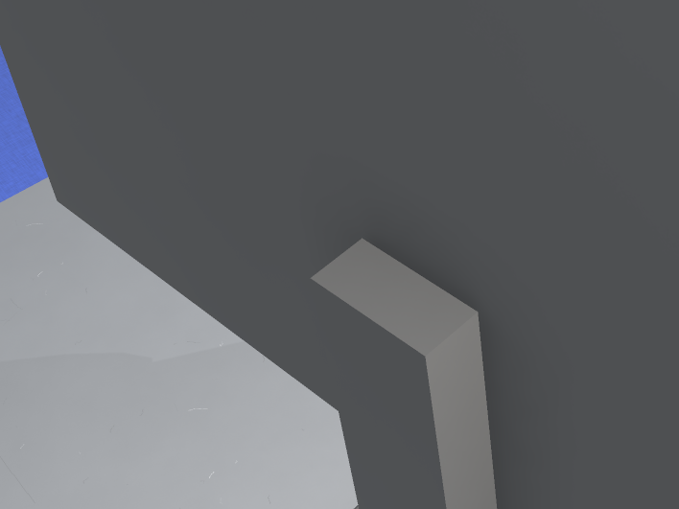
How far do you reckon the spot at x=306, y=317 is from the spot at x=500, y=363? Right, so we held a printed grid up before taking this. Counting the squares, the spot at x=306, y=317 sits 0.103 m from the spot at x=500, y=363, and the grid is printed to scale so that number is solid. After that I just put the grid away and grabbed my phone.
0.103 m
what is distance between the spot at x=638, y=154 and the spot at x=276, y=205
Around 0.174 m
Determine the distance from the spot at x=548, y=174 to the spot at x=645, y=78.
Around 0.051 m
